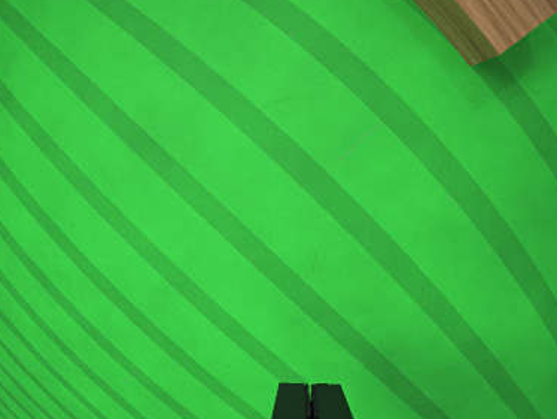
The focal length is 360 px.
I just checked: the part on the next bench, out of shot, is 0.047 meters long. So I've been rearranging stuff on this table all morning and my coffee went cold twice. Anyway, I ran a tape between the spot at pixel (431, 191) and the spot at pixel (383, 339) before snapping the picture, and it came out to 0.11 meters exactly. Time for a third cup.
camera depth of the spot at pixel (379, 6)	0.18 meters
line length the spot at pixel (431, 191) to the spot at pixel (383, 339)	0.11 meters
